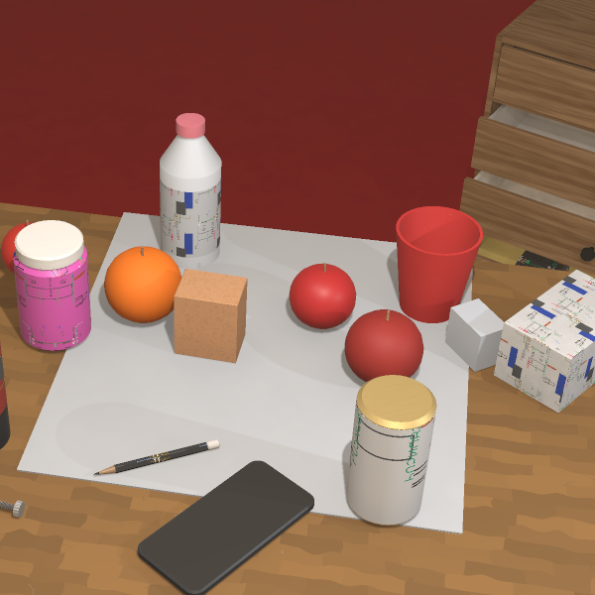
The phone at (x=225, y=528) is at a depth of 111.5 cm.
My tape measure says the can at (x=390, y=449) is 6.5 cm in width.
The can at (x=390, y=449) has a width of 6.5 cm.
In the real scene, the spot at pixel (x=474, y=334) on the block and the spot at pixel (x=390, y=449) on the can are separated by 24.9 cm, point to point.
